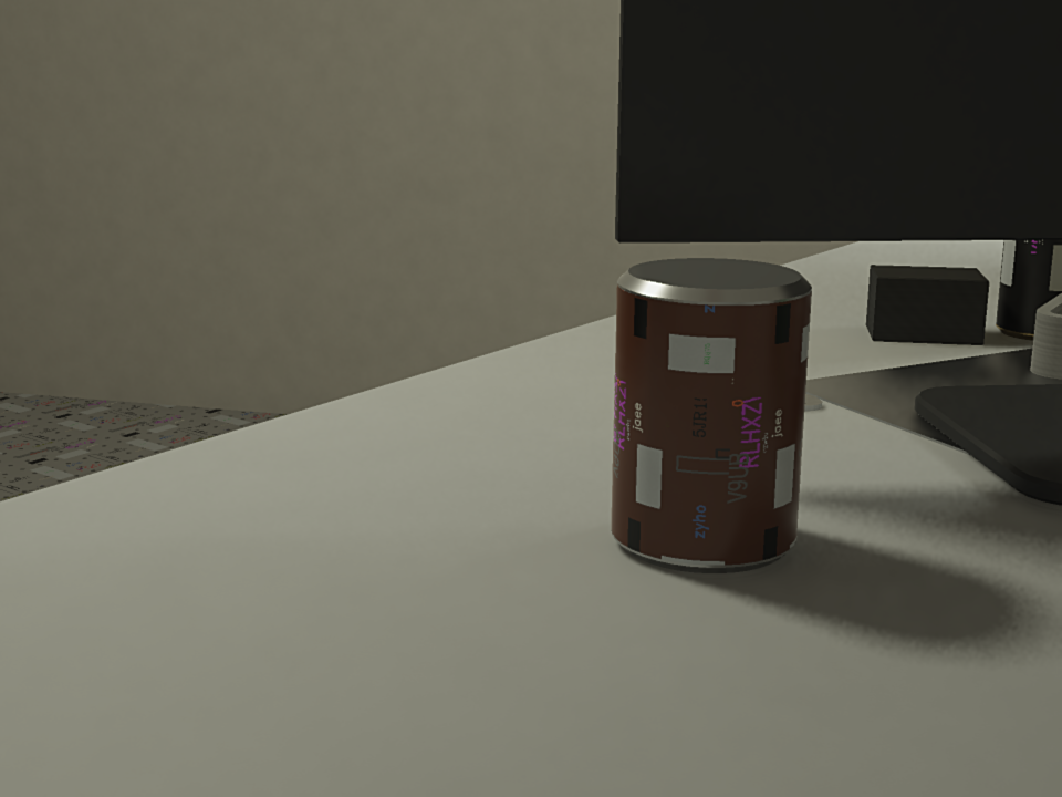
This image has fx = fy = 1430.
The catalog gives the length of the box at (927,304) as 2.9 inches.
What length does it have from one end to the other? 2.9 inches
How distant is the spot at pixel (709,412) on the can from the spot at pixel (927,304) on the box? Approximately 17.3 inches
